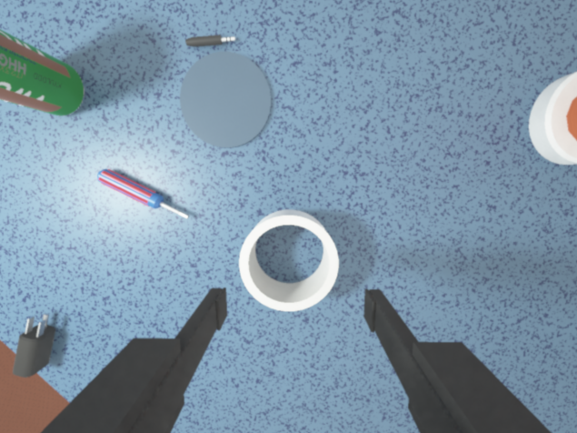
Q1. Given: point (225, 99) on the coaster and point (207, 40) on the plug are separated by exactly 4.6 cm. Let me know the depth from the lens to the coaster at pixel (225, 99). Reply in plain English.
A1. Depth: 21.7 cm.

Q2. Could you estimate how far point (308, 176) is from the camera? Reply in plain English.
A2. That's 22.9 cm.

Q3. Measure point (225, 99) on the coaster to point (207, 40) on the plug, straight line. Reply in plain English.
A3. I get 4.6 cm.

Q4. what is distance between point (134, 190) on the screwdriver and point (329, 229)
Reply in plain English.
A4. 17.1 cm

